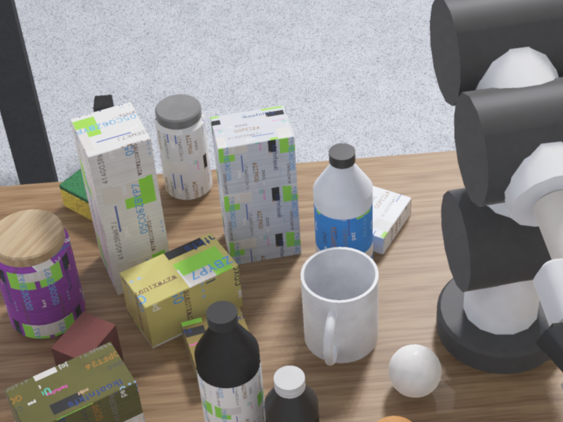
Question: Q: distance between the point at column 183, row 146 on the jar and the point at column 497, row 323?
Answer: about 45.2 cm

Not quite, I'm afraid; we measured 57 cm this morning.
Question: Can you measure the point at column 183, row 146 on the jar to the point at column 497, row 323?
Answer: 57 cm

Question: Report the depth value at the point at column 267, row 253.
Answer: about 176.6 cm

